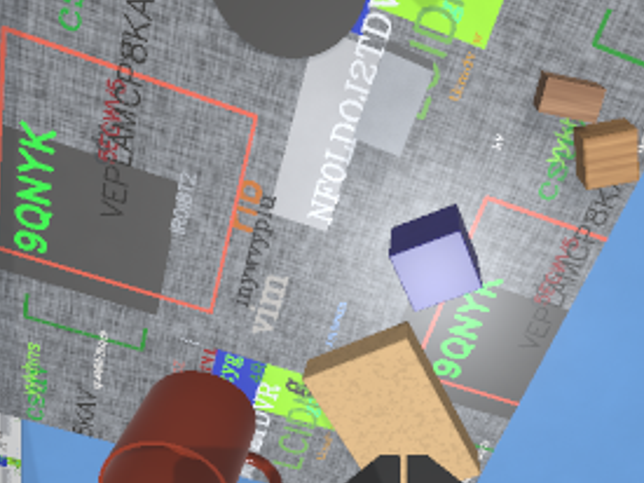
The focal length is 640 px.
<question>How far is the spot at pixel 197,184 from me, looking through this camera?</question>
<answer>The distance between the lens and the spot at pixel 197,184 is 17.6 inches.</answer>
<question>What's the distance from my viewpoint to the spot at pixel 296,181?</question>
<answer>Relative to the camera, the spot at pixel 296,181 sits at a depth of 17.2 inches.</answer>
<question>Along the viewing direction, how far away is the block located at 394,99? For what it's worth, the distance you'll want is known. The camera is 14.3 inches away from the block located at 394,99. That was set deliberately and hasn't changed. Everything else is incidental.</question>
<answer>The z-distance from the camera to the block located at 394,99 is 14.3 inches.</answer>
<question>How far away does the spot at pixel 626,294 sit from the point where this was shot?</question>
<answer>Along the camera's viewing axis, the spot at pixel 626,294 is 17.1 inches out.</answer>
